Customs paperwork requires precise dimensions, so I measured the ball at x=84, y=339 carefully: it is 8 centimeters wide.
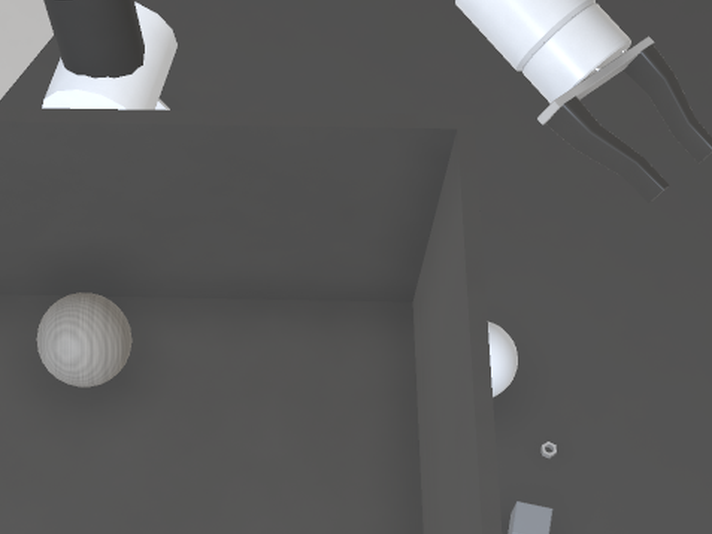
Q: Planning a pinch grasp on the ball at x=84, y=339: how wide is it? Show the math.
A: Actual size = 8.0 cm (given)
Answer: 8.0 cm
